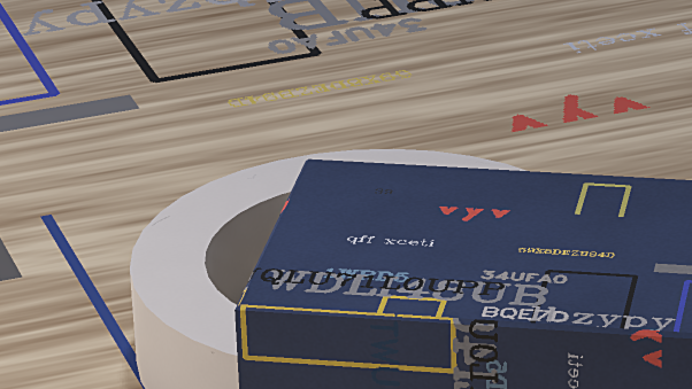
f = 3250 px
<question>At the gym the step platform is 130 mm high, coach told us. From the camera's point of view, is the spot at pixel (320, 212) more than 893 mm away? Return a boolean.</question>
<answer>false</answer>
